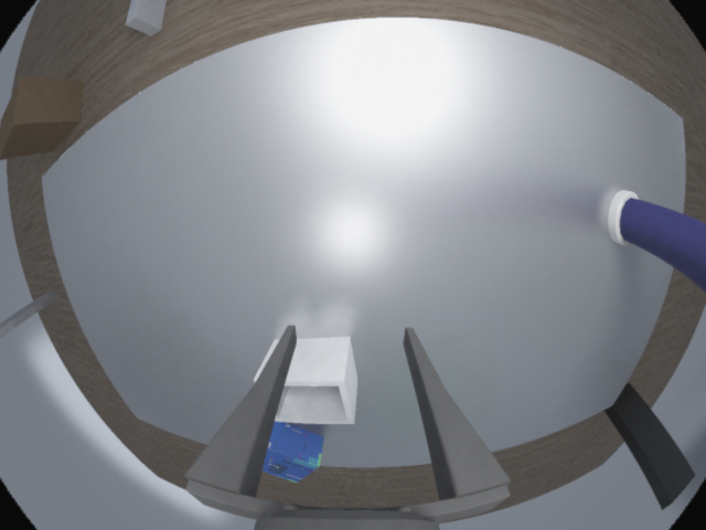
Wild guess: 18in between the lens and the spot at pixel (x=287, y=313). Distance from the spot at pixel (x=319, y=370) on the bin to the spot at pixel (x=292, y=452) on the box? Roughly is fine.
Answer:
~10in
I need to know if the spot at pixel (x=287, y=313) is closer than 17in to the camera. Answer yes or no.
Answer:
Yes
